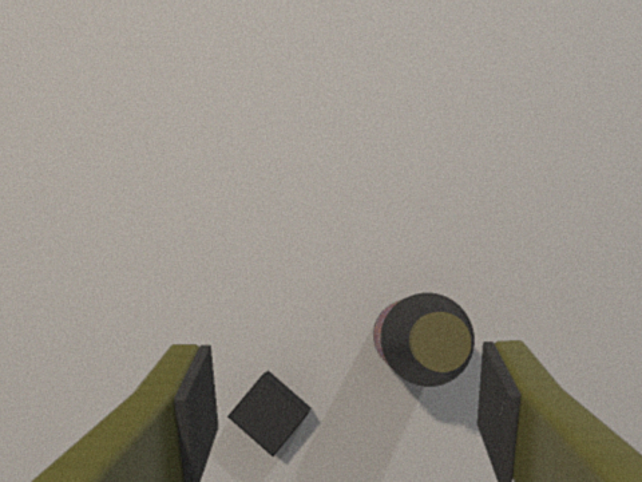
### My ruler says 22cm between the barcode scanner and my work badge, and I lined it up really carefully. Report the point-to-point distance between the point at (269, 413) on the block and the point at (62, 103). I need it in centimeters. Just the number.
30

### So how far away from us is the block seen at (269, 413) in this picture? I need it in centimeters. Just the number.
39.6

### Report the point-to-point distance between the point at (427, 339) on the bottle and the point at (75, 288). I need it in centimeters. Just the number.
29.5

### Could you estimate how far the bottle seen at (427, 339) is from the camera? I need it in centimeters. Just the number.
28.3

